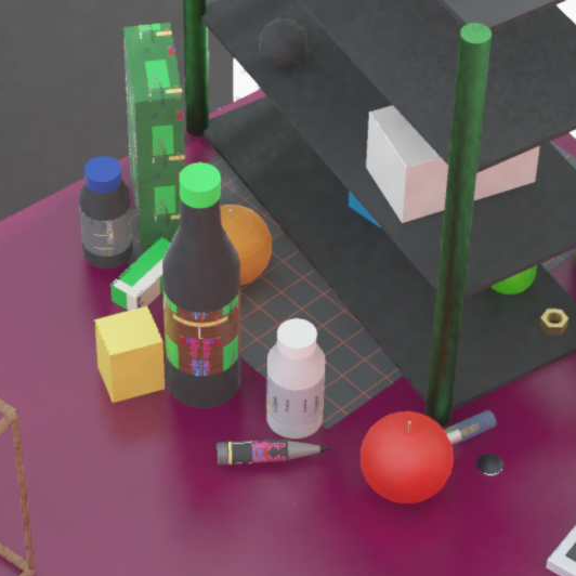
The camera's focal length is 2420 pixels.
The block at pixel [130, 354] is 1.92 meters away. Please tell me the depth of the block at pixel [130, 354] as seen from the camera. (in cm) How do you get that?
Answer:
Distance = 192.0 cm (from the question)
There's nothing to calculate: the depth is 192.0 cm.
